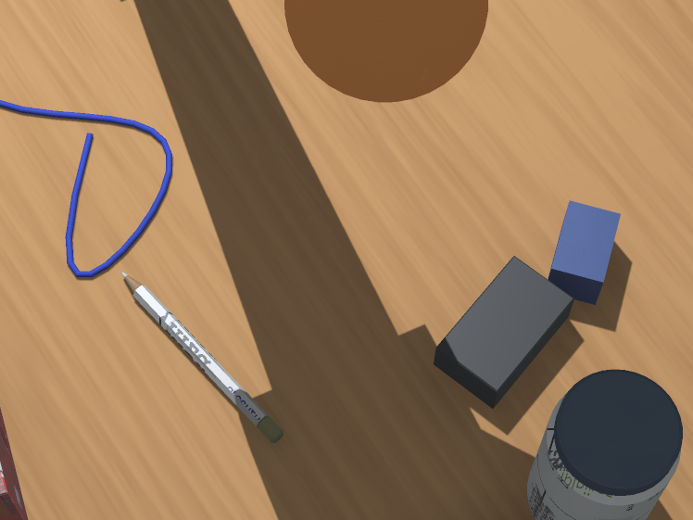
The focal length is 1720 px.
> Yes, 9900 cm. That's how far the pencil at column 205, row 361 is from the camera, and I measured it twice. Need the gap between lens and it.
It looks closer to 93.1 cm, so I'd double-check that 9900 cm.
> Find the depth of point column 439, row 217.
97.8 cm
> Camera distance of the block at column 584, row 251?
93.6 cm
